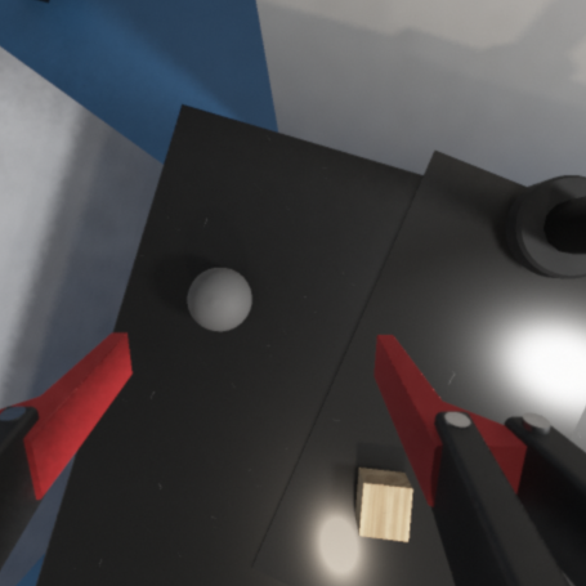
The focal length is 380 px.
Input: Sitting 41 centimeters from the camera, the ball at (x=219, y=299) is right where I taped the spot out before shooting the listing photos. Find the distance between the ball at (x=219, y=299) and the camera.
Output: 41 centimeters.
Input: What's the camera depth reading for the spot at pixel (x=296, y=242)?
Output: 48 centimeters.
